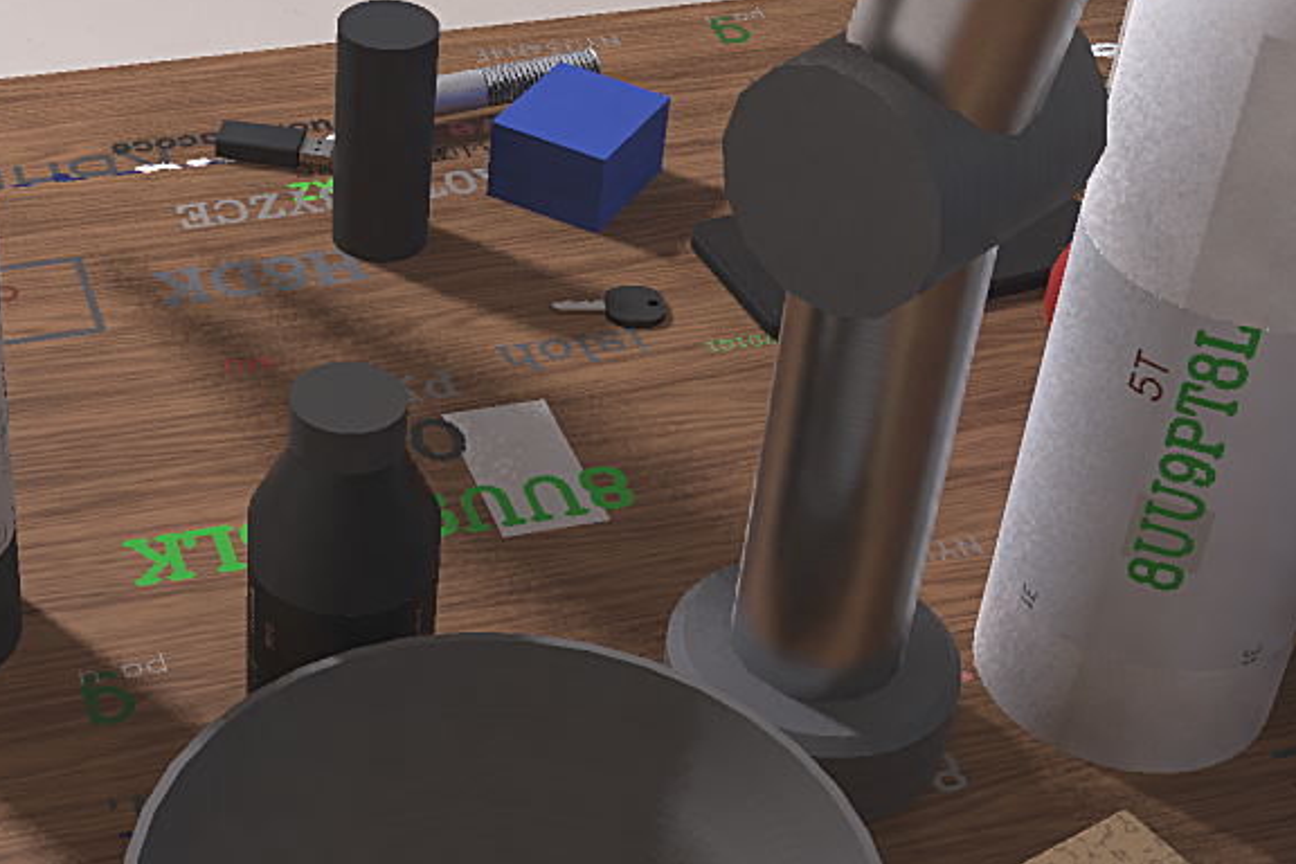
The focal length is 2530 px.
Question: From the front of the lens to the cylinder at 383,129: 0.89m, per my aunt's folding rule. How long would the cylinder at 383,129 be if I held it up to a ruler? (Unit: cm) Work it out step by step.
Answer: Depth = 89.0 cm (given)
Endpoints: (375, 262), (390, 1)
Span in pixels = sqrt((390 - 375)^2 + (262 - 1)^2) = 261 px
Physical span = depth * span in pixels / focal length = 89.0 * 261 / 2530 = 9.2 cm
